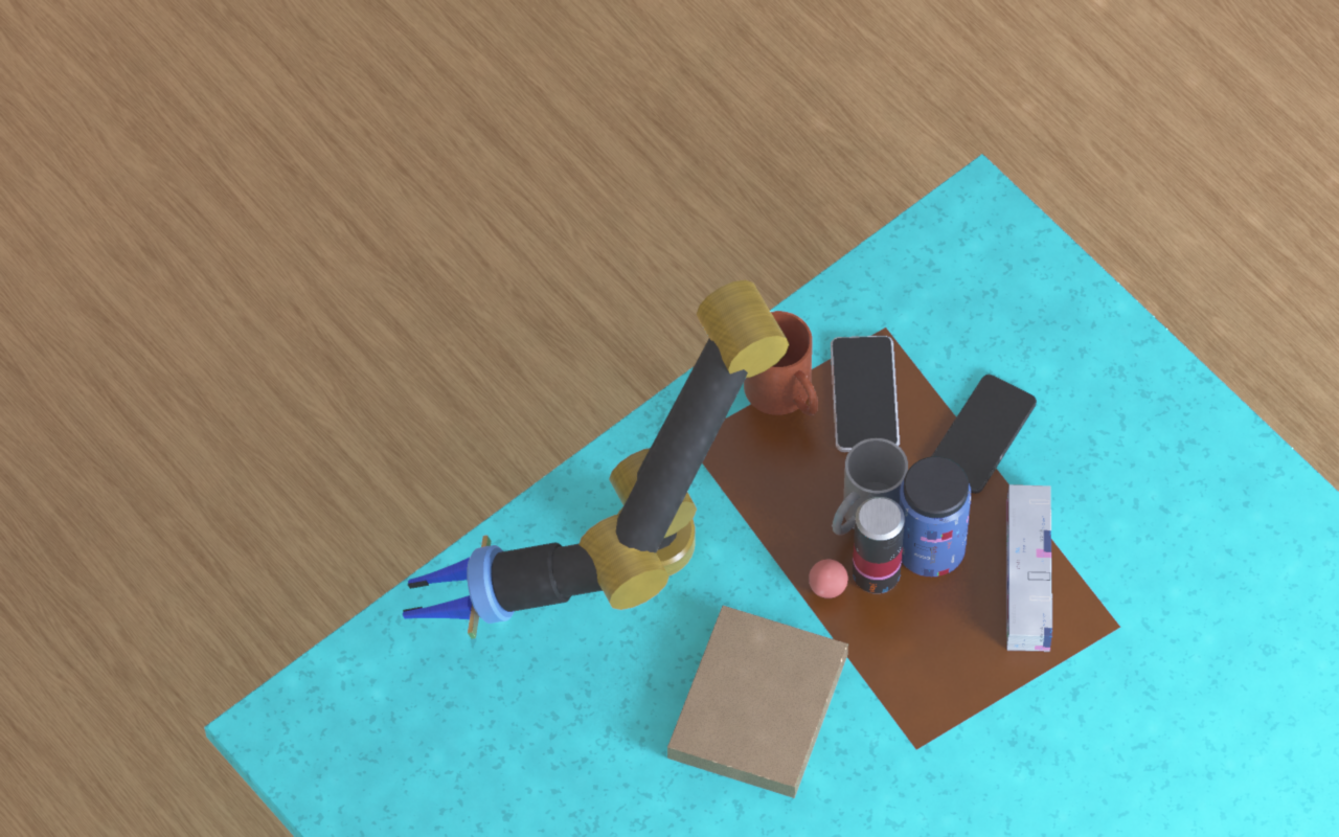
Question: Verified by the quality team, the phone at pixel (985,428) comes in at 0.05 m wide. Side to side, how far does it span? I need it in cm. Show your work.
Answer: Actual size ≈ 5.0 cm (from the question)
No estimate is needed, so the answer is 5.0 cm.
